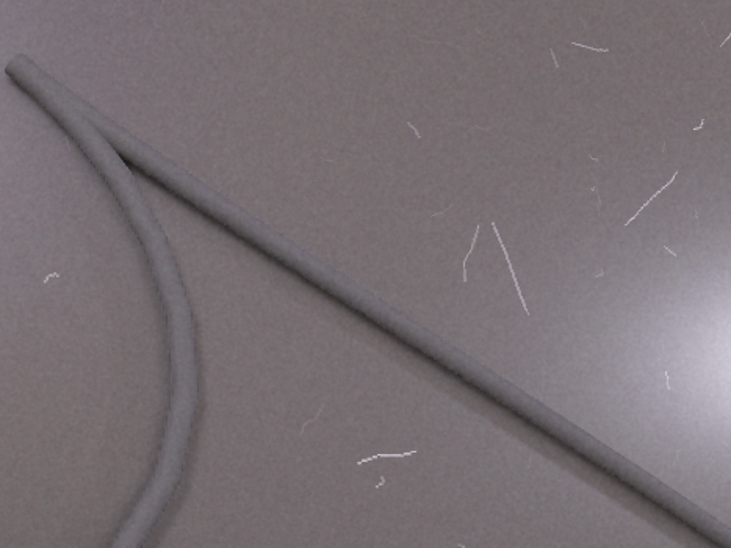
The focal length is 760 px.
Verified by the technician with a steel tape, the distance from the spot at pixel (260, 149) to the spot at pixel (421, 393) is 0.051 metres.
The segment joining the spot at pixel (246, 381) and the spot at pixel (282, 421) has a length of 0.009 metres.
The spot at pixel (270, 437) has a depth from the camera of 0.12 metres.
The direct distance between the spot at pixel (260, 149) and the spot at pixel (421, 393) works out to 0.051 metres.
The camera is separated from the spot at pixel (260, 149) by 0.129 metres.
